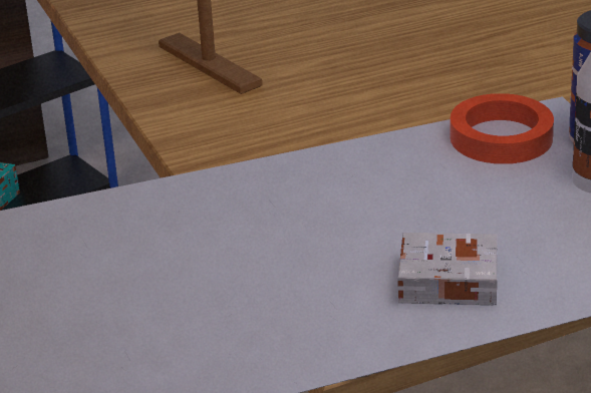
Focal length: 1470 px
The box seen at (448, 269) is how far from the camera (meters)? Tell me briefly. The camera is 1.28 m from the box seen at (448, 269).
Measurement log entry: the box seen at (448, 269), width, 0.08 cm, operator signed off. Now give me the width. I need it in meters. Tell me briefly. That 0.08 cm doesn't fit this picture. I'd estimate 0.08 m.
